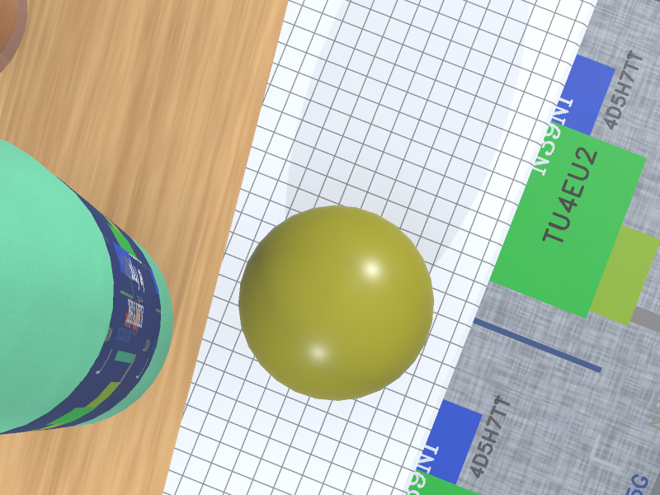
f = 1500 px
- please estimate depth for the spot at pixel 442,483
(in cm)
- About 142.4 cm
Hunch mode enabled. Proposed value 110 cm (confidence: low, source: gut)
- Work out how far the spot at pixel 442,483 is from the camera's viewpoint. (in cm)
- About 142.4 cm
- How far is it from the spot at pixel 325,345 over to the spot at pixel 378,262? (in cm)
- About 3.2 cm
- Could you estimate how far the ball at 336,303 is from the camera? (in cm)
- About 48 cm
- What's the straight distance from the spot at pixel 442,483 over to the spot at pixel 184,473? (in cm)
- About 90.9 cm
